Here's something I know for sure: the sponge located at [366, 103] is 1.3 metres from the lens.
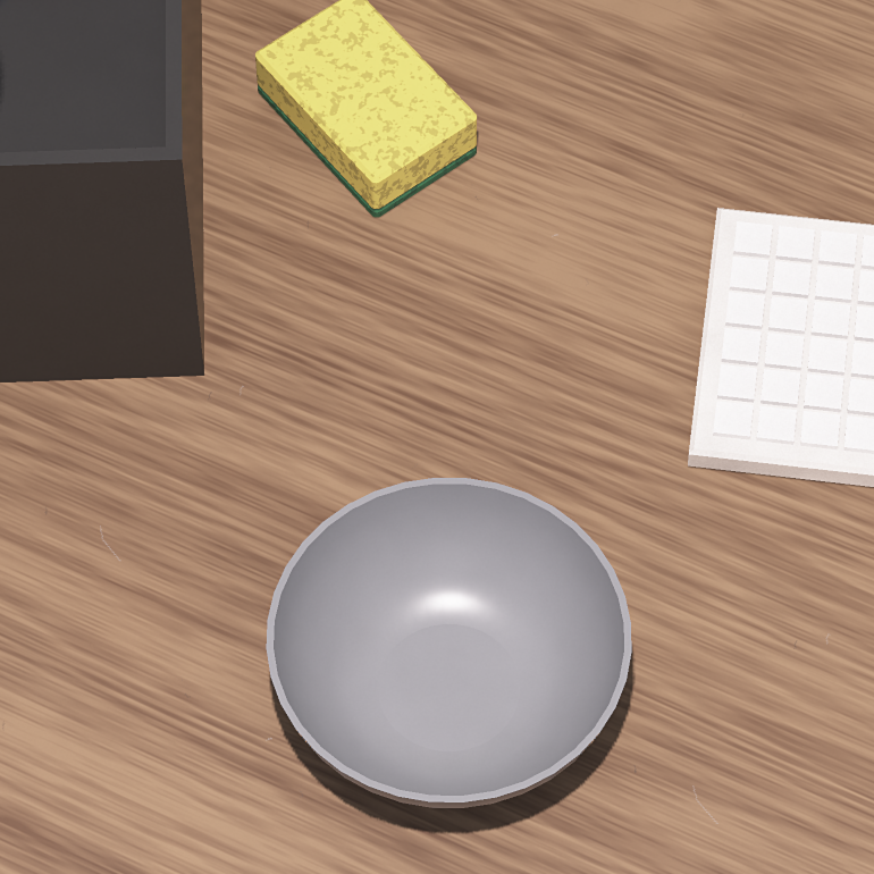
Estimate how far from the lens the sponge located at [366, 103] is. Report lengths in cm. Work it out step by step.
Depth = 130.0 cm (as stated)
No estimate is needed, so the answer is 130.0 cm.
